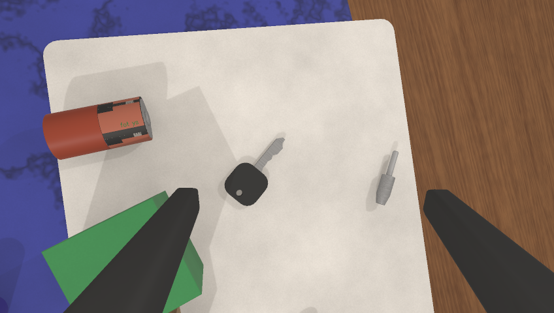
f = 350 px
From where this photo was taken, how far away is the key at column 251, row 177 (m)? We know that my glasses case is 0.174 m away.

That's 0.225 m.

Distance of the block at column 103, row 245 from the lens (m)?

The depth is 0.162 m.

